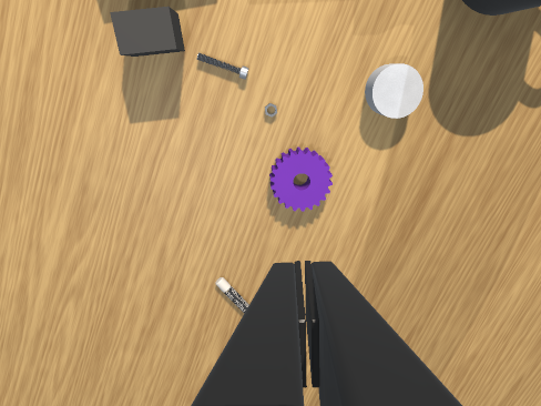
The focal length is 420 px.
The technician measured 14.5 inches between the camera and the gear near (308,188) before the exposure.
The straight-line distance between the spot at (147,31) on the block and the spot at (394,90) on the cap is 7.5 inches.
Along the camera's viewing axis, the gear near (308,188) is 14.5 inches out.
